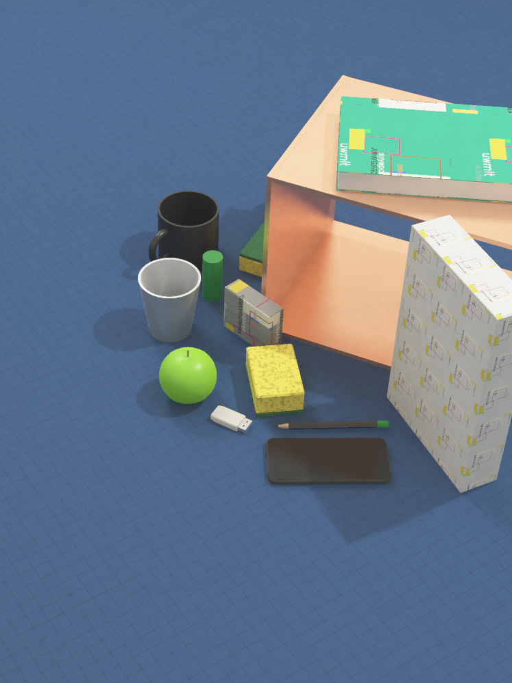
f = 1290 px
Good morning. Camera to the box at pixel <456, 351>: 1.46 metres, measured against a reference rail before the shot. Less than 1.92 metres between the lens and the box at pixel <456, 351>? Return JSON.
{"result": true}

